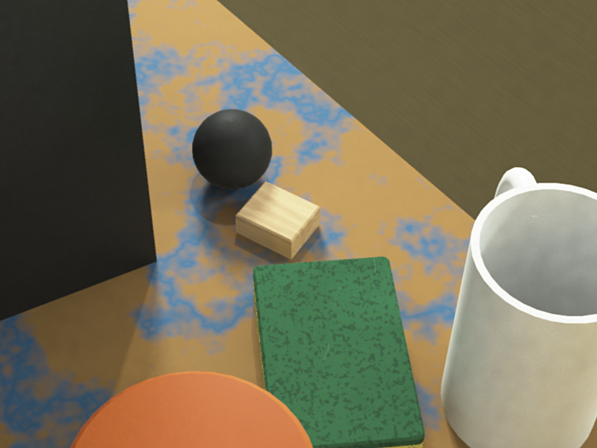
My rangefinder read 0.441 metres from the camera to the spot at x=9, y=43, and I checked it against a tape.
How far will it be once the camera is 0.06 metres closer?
0.381 metres
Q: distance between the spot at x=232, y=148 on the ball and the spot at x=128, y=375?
0.12 metres
